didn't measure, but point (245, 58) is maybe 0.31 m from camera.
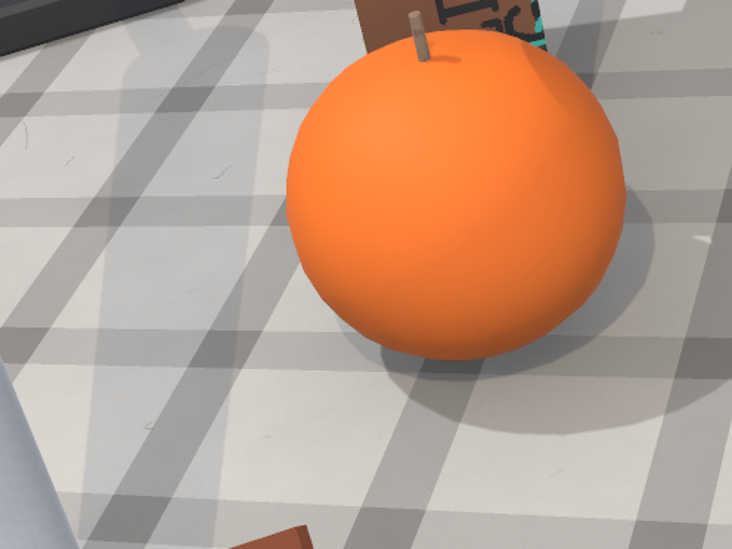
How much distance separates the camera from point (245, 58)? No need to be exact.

0.54 m.

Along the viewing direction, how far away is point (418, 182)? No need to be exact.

0.36 m.

